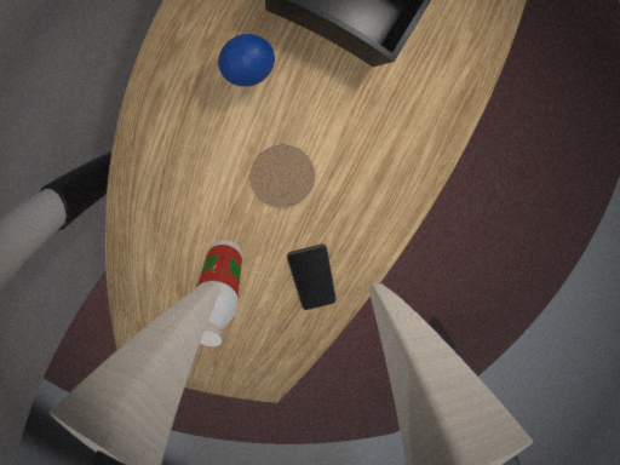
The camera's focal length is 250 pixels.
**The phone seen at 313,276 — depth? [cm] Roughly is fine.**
44

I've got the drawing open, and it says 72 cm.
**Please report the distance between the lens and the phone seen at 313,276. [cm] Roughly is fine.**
72

